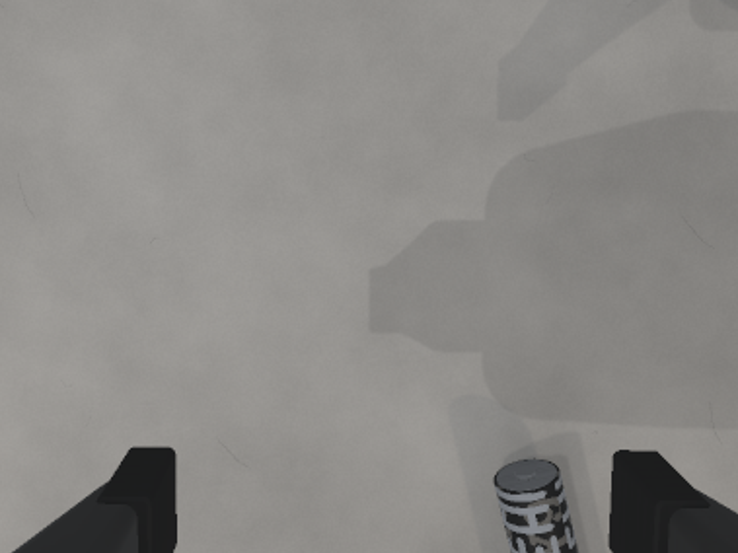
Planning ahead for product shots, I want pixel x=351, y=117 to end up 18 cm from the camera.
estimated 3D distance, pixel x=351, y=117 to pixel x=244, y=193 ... 4.1 cm.
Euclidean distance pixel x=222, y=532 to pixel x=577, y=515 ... 11.8 cm.
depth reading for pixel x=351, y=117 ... 24 cm.
